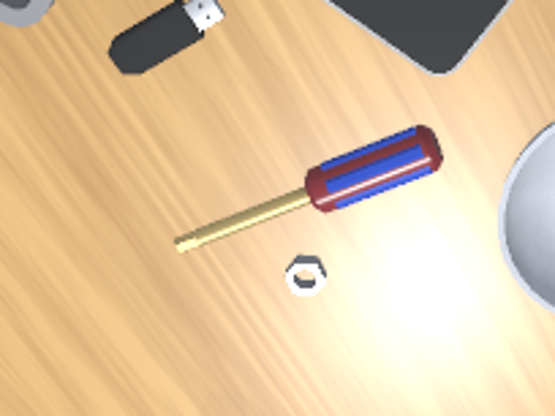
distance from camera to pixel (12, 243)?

~57.5 cm

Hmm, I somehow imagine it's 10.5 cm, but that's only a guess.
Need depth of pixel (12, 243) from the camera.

~57.5 cm

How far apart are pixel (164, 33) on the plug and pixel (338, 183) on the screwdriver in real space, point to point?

~9.3 cm

